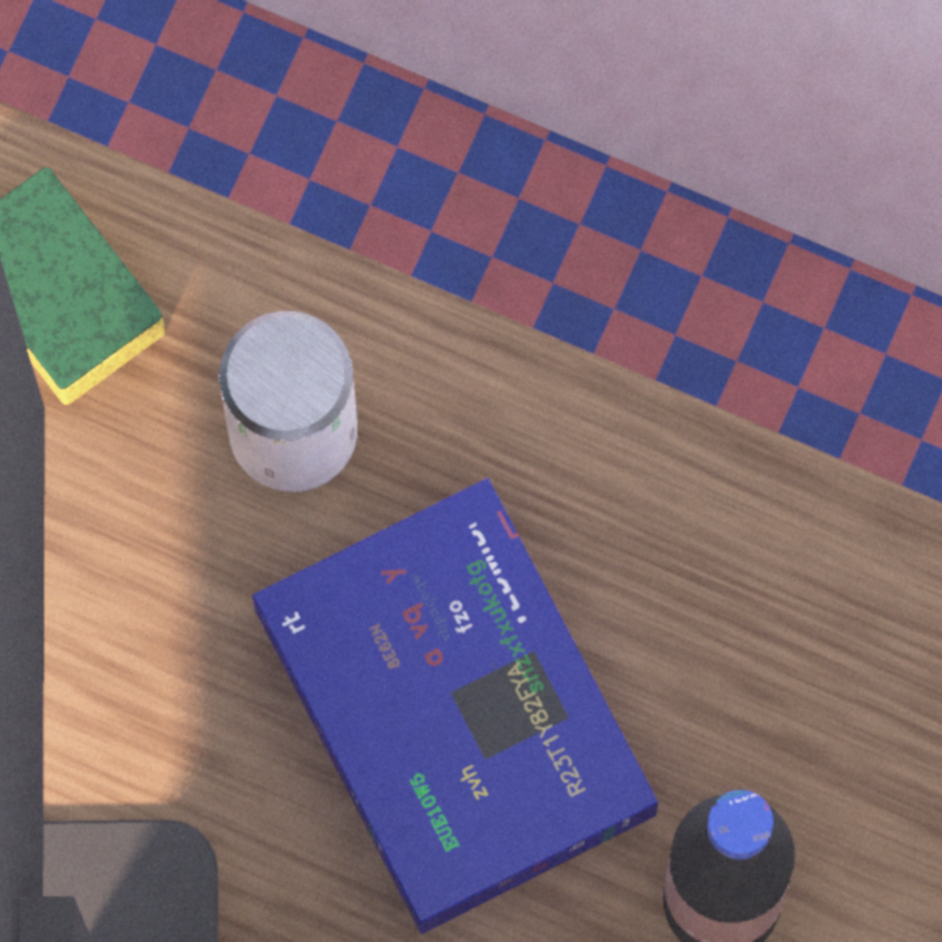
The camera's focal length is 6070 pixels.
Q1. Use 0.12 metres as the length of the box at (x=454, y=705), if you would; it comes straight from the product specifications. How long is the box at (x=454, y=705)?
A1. 0.12 metres.

